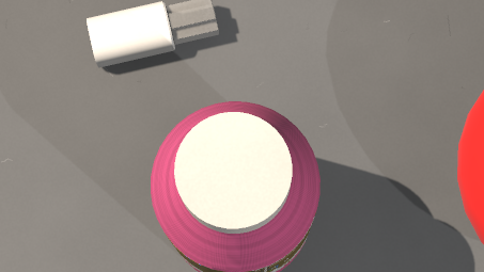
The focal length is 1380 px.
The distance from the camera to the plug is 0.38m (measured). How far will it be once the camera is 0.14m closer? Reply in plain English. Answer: That would be 0.24m.
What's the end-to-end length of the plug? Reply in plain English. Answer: It's 0.035m long.
